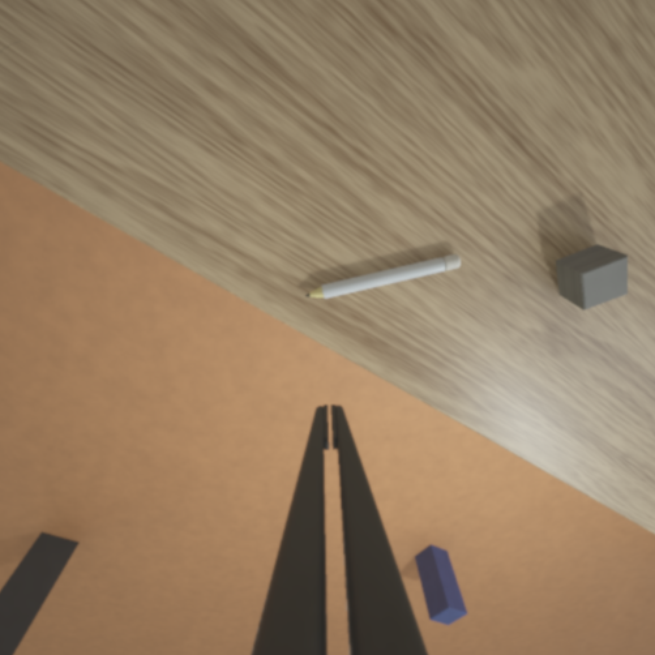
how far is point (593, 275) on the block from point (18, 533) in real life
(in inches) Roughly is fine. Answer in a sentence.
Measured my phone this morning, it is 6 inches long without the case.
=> My estimate is 97 inches.
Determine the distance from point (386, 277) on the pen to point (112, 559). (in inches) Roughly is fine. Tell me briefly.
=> Around 93 inches, point to point.
